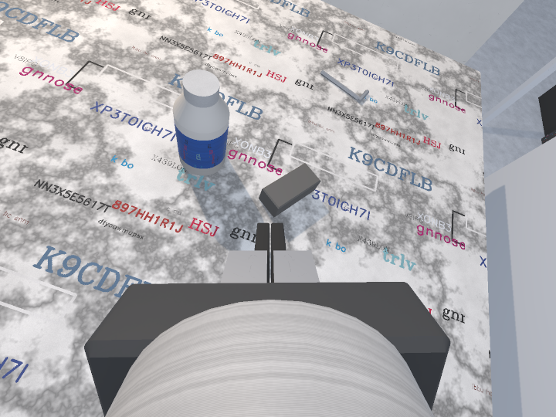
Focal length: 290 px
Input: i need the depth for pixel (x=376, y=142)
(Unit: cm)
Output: 41.1 cm
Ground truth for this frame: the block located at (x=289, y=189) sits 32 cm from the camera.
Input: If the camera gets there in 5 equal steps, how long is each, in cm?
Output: 6.4 cm
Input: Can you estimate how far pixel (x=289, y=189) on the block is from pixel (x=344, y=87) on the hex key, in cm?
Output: 22.1 cm
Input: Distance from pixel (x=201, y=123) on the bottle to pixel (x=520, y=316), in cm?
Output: 67.3 cm
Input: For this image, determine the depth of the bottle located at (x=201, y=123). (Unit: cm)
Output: 26 cm
